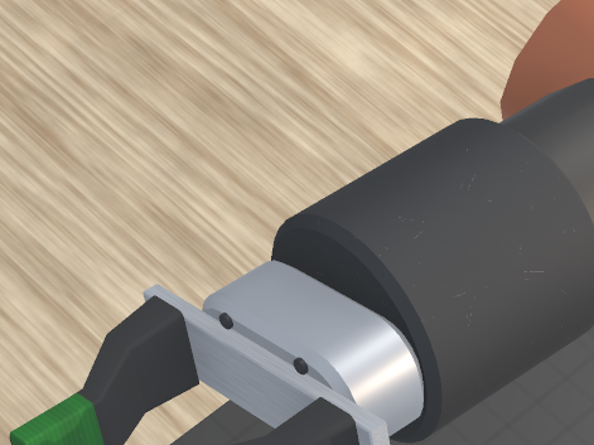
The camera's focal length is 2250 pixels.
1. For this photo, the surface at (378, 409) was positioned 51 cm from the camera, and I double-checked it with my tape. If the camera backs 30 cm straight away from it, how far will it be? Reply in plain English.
Going by the figure you gave, it's 81 cm.
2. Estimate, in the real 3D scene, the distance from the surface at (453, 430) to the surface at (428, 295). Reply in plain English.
37.3 cm
